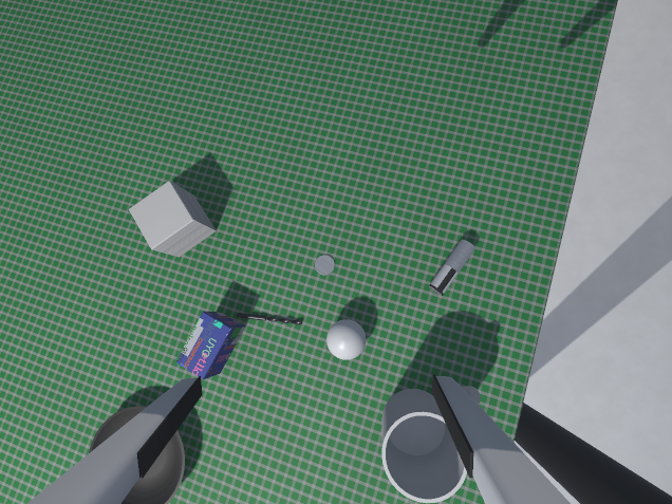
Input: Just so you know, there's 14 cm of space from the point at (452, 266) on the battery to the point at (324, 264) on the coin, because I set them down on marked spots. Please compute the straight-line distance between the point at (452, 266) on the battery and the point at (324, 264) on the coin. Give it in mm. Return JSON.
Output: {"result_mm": 140}
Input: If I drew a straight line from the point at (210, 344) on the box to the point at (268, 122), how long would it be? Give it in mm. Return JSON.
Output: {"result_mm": 276}
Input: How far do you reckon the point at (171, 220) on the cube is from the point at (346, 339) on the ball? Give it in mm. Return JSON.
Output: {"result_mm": 225}
